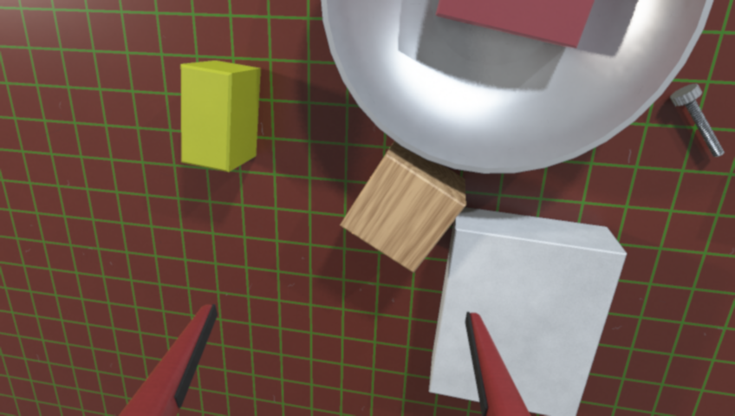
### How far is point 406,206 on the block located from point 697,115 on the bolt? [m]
0.176 meters

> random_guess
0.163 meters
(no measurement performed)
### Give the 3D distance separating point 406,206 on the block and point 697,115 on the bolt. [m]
0.176 meters

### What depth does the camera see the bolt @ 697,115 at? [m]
0.27 meters

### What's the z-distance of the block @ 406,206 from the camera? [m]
0.275 meters

